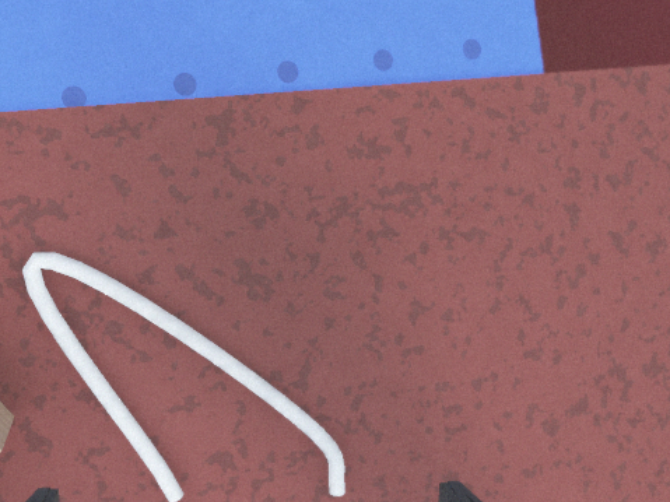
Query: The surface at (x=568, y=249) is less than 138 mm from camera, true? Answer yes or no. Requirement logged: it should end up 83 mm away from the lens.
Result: no
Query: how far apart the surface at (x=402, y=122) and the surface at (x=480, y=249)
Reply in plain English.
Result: Just about 58 mm.
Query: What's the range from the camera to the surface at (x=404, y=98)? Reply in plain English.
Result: Depth: 237 mm.
